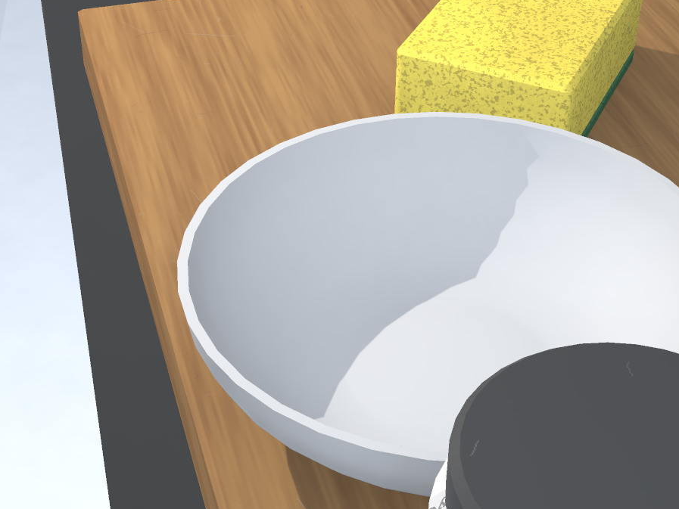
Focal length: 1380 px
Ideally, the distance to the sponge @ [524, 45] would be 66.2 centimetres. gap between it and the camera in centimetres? 50.2 centimetres
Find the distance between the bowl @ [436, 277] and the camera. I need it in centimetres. 45.2 centimetres
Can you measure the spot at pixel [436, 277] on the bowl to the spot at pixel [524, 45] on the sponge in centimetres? 10.3 centimetres
